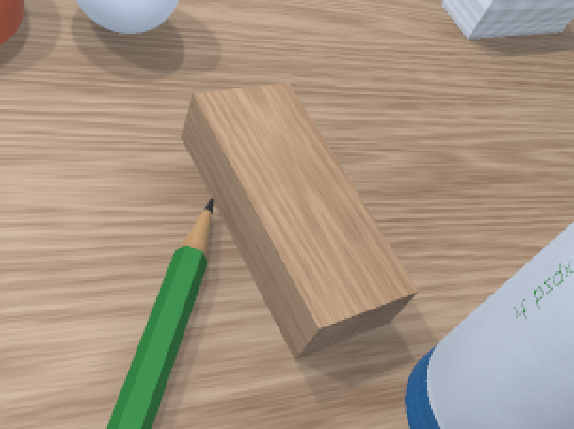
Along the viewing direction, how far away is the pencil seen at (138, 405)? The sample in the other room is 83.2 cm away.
16.6 cm
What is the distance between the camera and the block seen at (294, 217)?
20.1 cm
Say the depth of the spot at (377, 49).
30.2 cm
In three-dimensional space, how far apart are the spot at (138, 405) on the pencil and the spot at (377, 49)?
20 cm
